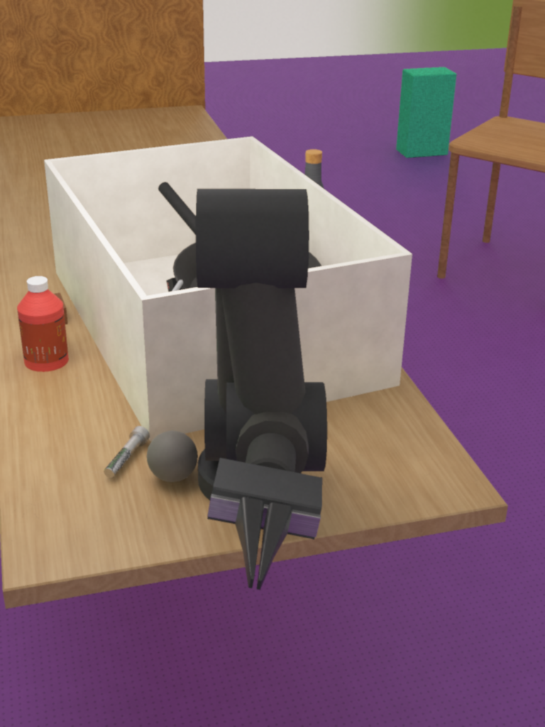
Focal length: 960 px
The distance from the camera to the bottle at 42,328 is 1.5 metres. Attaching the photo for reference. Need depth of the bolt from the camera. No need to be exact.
The camera is 1.3 metres from the bolt.

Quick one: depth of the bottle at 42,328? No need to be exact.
The stated value is 1.5 metres.

